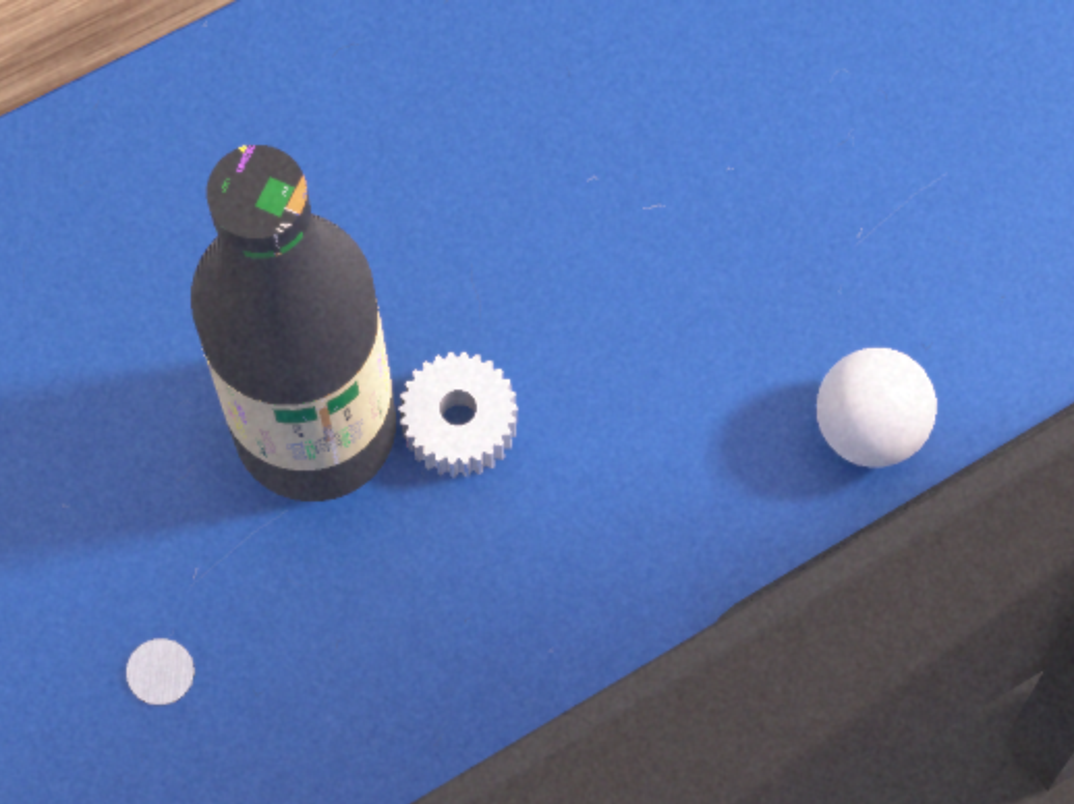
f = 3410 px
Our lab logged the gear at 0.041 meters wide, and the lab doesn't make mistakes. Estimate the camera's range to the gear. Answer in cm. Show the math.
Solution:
Physical size: about 4.1 cm (your figure)
Edge pixels: (401, 415), (515, 415)
Apparent size = 515 - 401 = 114 px
Distance = focal length * physical size / apparent size = 3410 * 4.1 / 114 = 122.6 cm
